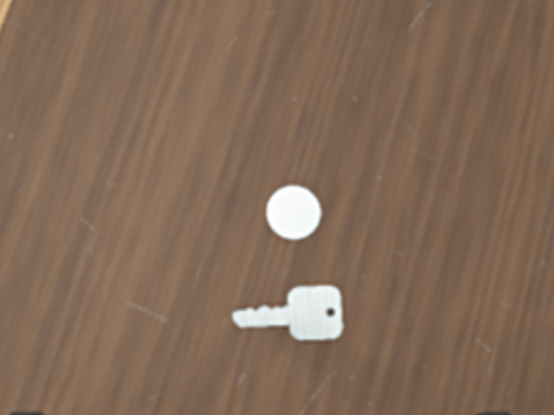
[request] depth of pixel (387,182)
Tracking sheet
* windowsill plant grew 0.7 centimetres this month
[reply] 23.8 centimetres.
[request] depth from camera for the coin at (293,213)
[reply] 22.8 centimetres.
